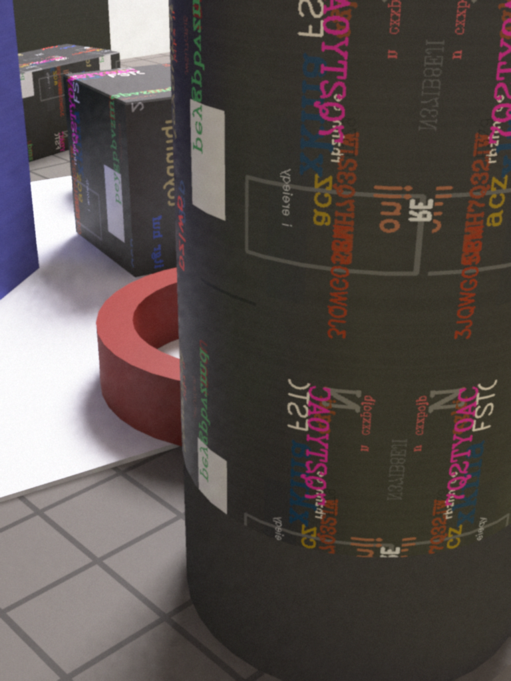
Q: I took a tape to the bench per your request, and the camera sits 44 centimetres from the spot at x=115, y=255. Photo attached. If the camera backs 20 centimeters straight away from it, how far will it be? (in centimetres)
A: 64 centimeters
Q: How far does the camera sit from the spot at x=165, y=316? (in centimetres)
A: 36.5 centimeters
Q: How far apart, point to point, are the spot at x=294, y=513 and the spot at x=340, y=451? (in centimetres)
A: 1.9 centimeters
